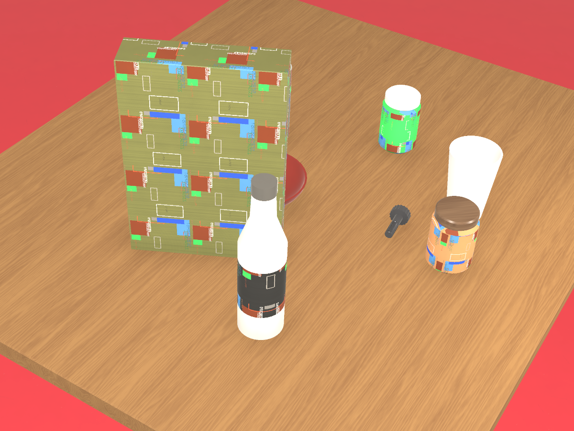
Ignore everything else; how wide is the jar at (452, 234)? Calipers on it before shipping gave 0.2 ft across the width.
Based on your figure, 0.2 ft.
